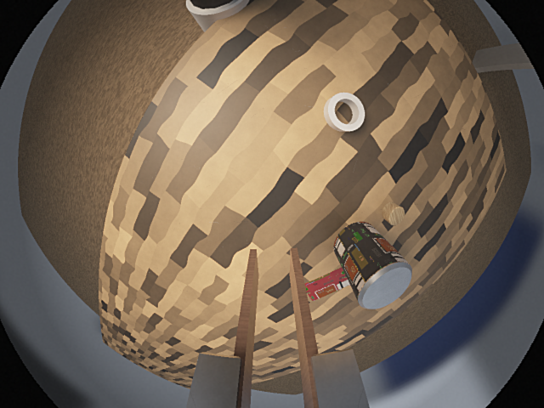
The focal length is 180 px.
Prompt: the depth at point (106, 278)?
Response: 0.311m

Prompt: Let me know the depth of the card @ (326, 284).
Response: 0.294m

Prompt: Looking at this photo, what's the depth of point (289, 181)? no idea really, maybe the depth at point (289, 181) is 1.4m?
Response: 0.232m

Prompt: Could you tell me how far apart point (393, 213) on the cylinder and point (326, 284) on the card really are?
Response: 0.165m

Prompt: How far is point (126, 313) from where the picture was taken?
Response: 0.362m

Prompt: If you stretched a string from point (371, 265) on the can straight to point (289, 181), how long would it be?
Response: 0.142m

